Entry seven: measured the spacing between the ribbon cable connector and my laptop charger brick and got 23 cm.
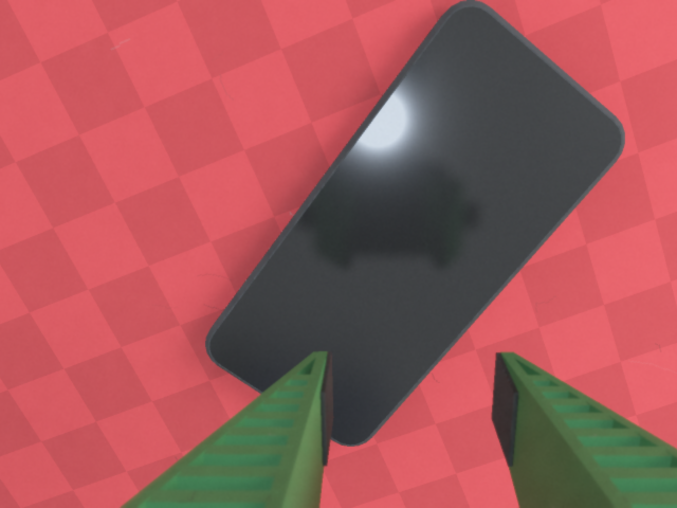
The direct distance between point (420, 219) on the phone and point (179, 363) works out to 10 cm.
